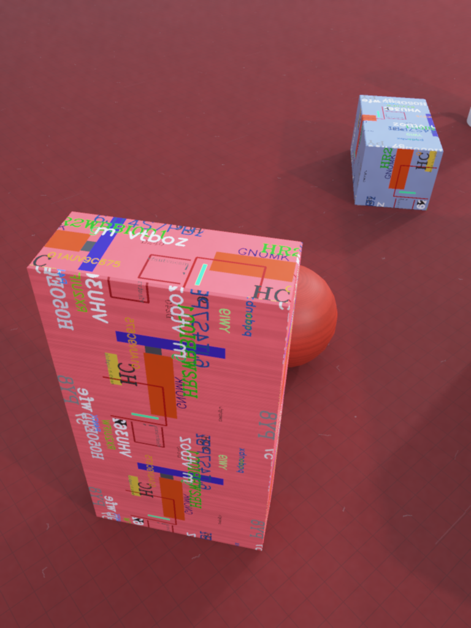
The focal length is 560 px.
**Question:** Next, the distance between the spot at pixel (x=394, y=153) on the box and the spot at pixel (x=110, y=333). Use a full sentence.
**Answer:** The vector from the spot at pixel (x=394, y=153) on the box to the spot at pixel (x=110, y=333) has a length of 39.4 cm.

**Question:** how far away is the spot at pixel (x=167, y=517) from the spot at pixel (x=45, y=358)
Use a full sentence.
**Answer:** The Euclidean distance from the spot at pixel (x=45, y=358) to the spot at pixel (x=167, y=517) measures 16 cm.

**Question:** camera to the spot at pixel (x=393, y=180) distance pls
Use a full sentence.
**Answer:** The spot at pixel (x=393, y=180) is at a depth of 53.2 cm.

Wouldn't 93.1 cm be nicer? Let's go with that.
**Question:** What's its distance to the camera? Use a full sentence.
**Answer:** In camera coordinates, the spot at pixel (x=393, y=180) has a depth of 53.2 cm.

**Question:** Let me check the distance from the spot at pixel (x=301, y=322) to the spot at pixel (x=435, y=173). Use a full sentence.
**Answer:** The distance from the spot at pixel (x=301, y=322) to the spot at pixel (x=435, y=173) is 26.5 cm.

